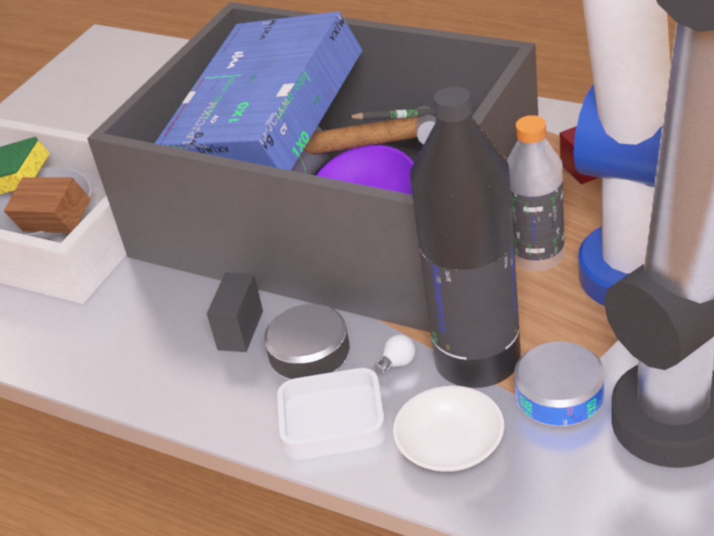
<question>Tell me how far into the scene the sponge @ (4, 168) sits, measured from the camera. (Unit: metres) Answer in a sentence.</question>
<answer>Seen from the camera, the sponge @ (4, 168) lies at a depth of 1.441 metres.</answer>
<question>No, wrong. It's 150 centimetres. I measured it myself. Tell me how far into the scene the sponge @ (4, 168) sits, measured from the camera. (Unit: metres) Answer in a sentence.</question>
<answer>Measured from the camera, the sponge @ (4, 168) is 1.5 metres away.</answer>
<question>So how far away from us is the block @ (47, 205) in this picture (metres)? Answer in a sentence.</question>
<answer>Measured from the camera, the block @ (47, 205) is 1.427 metres away.</answer>
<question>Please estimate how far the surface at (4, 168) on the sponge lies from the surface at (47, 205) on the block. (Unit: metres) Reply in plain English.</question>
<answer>Straight-line distance, the surface at (4, 168) on the sponge to the surface at (47, 205) on the block: 0.114 metres.</answer>
